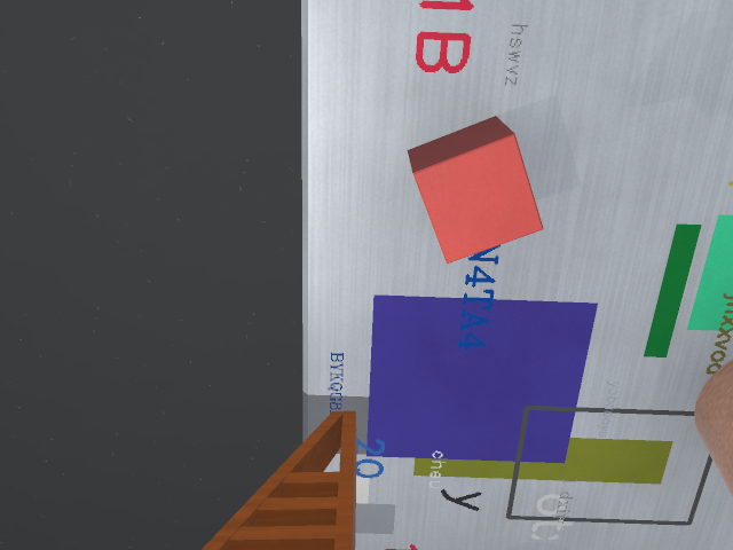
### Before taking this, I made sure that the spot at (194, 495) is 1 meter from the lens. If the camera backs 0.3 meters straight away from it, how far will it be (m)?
1.3 meters

